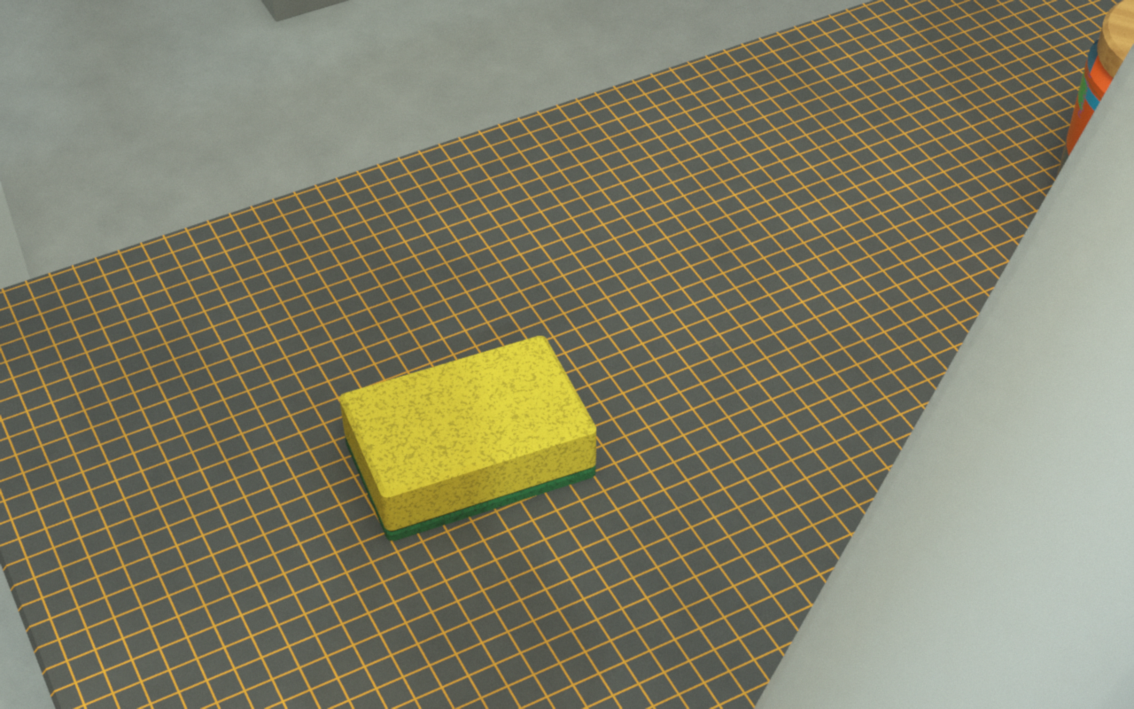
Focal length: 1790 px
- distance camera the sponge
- It's about 28.6 inches away.
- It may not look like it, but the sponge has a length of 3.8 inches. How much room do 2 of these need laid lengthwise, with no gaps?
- That comes to 7.6 inches.
